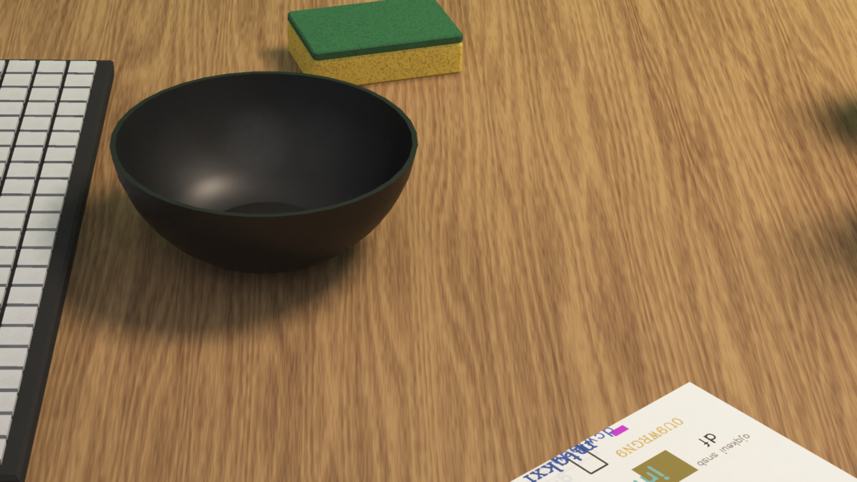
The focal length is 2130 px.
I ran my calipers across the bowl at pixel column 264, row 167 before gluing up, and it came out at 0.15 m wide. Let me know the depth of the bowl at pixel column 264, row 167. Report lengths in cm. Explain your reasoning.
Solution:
Real size = 15.0 cm (your figure)
Endpoints: (117, 172), (409, 172)
Size in the image = 409 - 117 = 292 px
Depth = focal length * real size / size in the image = 2130 * 15.0 / 292 = 109.4 cm
